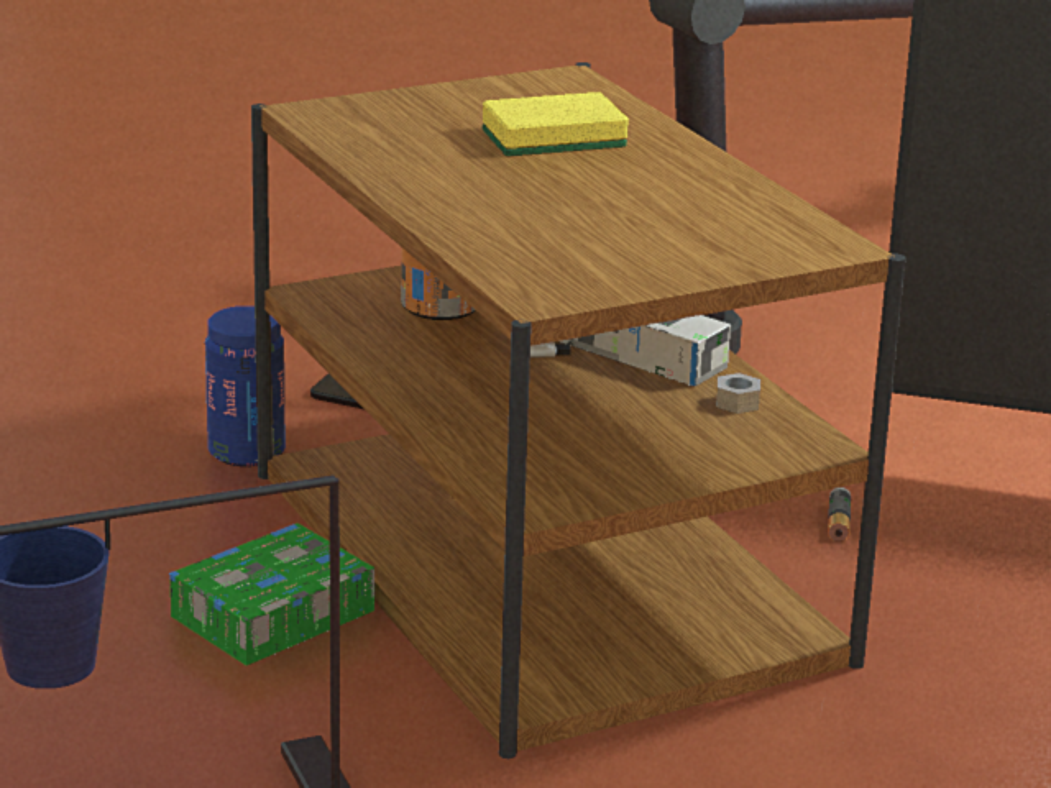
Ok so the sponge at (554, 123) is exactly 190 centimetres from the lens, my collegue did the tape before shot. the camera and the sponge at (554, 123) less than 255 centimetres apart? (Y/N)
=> Y
